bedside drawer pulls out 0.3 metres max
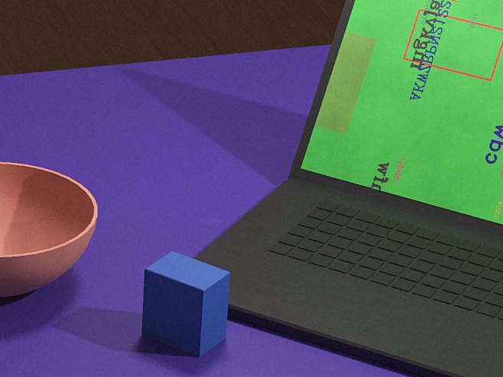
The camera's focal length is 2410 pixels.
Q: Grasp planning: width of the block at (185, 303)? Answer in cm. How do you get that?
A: Distance from the camera ~ 192.2 cm
Edges: (143, 301), (227, 306)
Size in pixels = sqrt((227 - 143)**2 + (306 - 301)**2) = 84 px
Actual size = distance from the camera * size in pixels / focal length = 192.2 * 84 / 2410 = 6.7 cm
